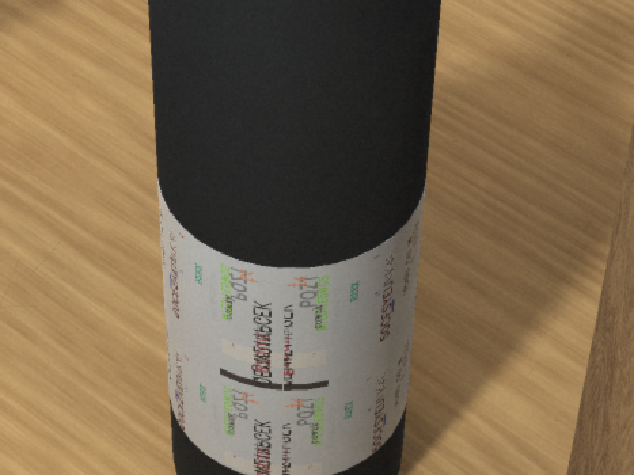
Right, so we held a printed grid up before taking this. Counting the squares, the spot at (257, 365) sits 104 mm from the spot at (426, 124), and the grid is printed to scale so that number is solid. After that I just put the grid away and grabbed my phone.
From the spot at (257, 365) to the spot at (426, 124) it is 104 mm.
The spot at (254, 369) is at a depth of 688 mm.
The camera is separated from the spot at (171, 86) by 615 mm.
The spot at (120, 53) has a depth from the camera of 936 mm.
